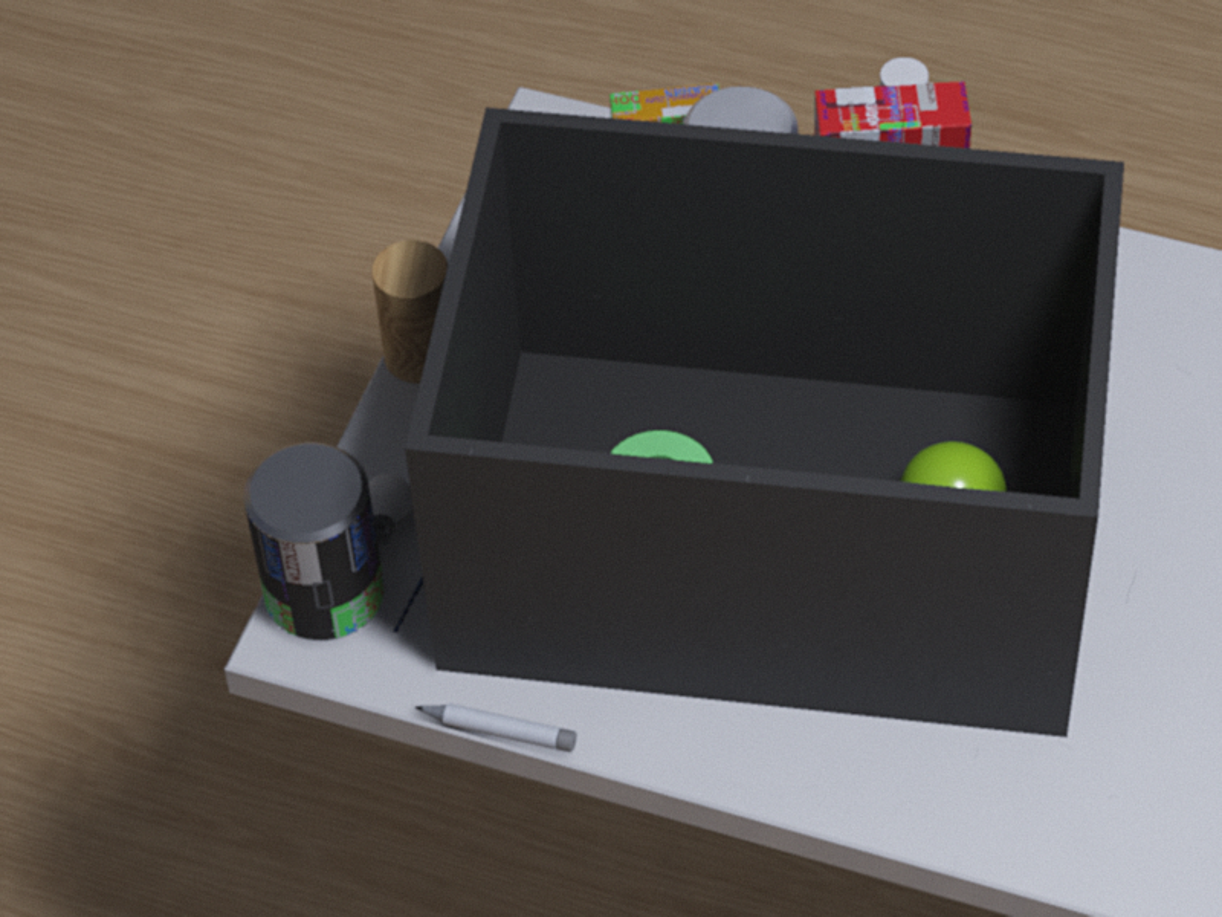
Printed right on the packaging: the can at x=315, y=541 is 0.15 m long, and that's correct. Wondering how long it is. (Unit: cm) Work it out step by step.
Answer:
Actual size = 15.0 cm (given)
There's nothing to calculate: the length is 15.0 cm.
